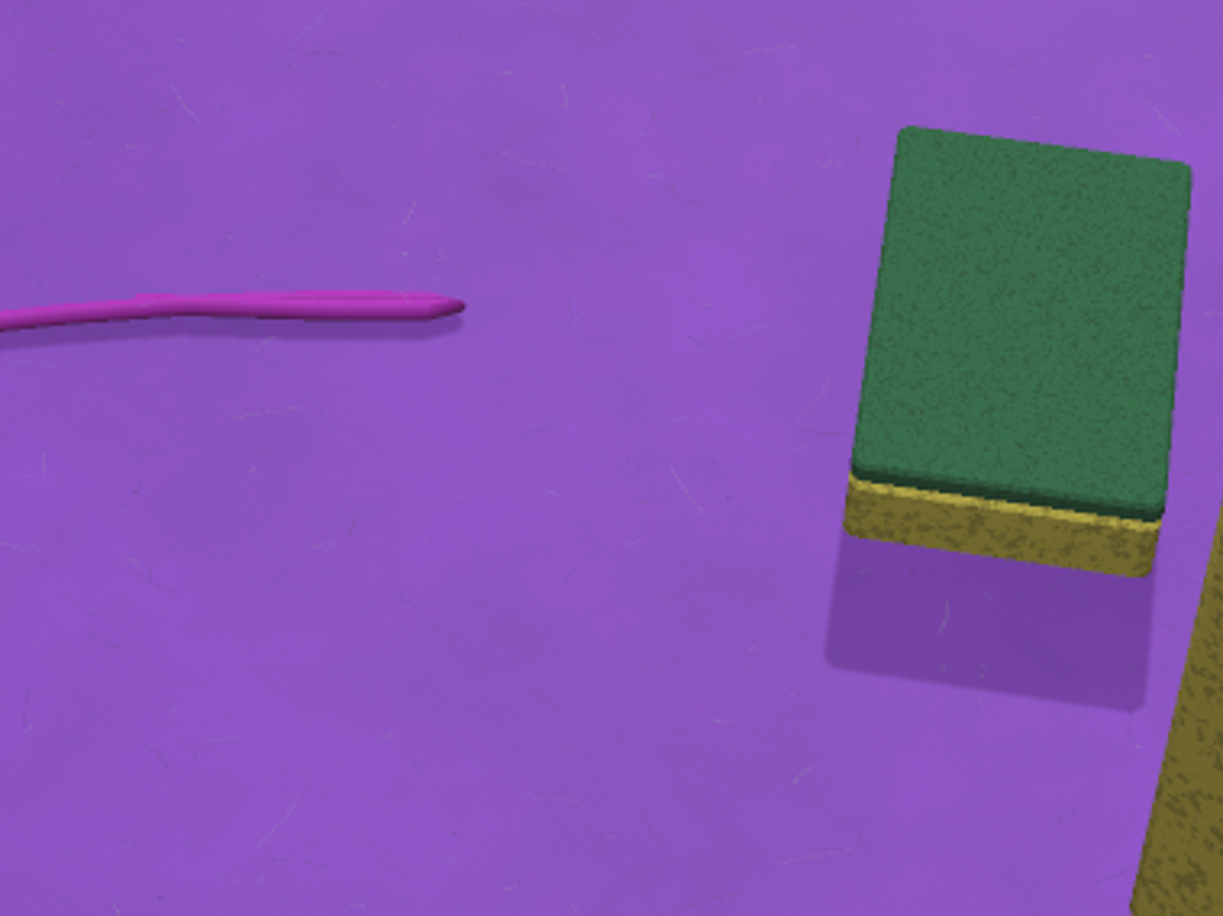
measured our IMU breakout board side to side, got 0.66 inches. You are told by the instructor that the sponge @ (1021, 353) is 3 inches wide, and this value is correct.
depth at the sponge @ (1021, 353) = 44 inches
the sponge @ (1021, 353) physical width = 3 inches
